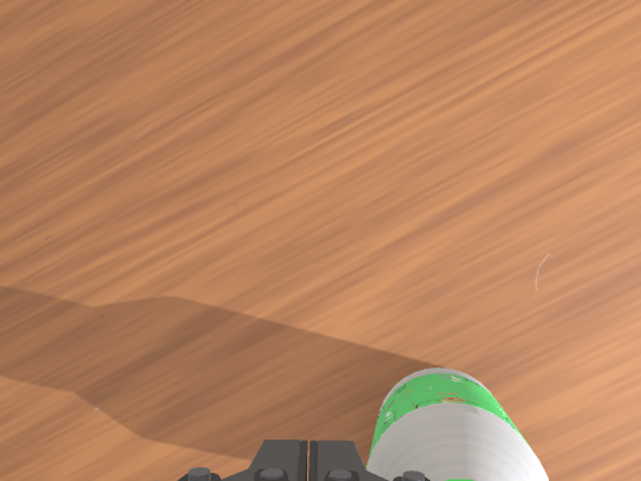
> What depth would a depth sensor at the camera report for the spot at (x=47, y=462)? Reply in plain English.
Seen from the camera, the spot at (x=47, y=462) lies at a depth of 26.9 cm.
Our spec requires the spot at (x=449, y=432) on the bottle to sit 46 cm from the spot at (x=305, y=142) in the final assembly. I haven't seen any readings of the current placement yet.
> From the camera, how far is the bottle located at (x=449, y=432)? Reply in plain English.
In camera coordinates, the bottle located at (x=449, y=432) has a depth of 15.9 cm.
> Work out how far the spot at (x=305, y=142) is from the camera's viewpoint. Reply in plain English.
The camera is separated from the spot at (x=305, y=142) by 26.1 cm.
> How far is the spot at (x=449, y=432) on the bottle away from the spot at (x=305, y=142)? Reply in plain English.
Measured point to point, the spot at (x=449, y=432) on the bottle and the spot at (x=305, y=142) are 14.3 cm apart.
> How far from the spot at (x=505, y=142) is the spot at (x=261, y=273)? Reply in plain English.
The segment joining the spot at (x=261, y=273) and the spot at (x=505, y=142) has a length of 11.6 cm.
